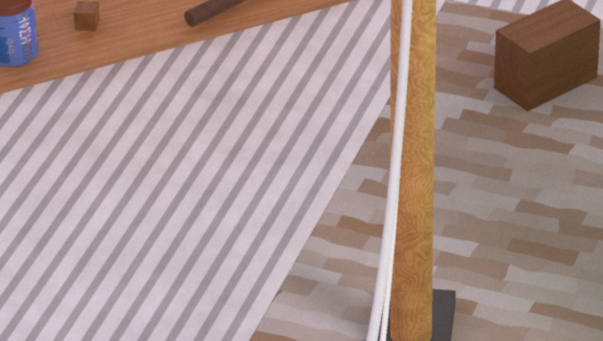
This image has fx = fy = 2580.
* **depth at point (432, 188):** 1.67 meters
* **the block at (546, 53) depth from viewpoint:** 1.96 meters
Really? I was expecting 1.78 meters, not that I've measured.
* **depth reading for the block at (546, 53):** 1.96 meters
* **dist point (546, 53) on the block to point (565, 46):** 0.02 meters
